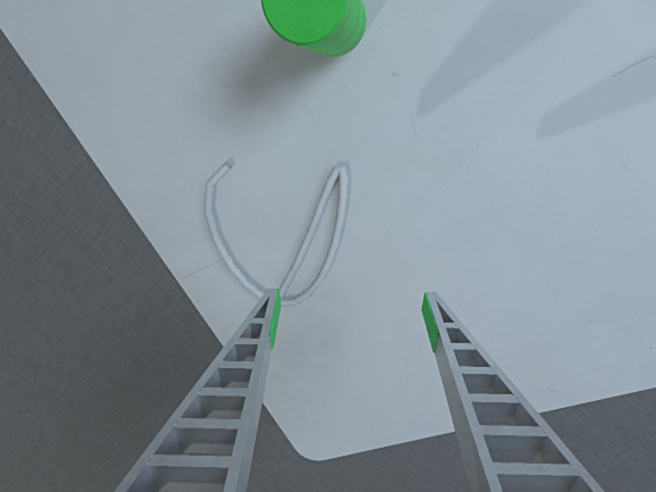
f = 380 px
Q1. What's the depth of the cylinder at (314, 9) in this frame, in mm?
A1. 131 mm

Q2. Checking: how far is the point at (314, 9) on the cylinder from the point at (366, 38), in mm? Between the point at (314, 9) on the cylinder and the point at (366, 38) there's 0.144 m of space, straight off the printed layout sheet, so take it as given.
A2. 144 mm

